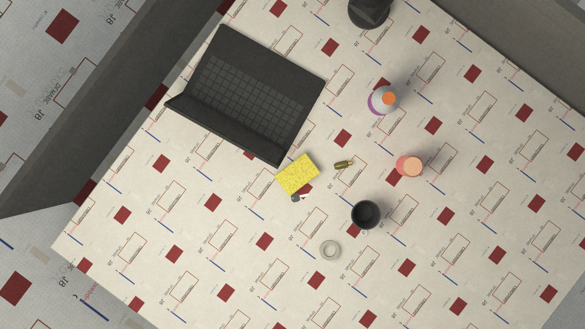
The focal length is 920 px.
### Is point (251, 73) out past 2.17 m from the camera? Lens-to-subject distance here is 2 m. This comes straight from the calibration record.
No.

